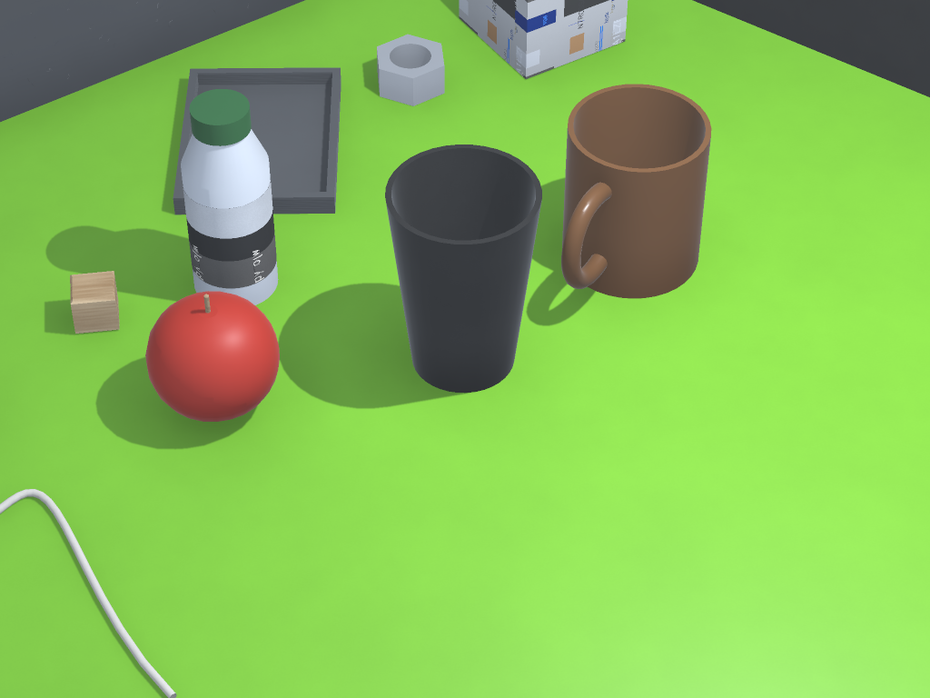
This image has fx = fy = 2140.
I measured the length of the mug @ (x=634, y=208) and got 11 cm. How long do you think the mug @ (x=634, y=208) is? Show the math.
True span ≈ 11.0 cm (given)
No estimate is needed, so the answer is 11.0 cm.
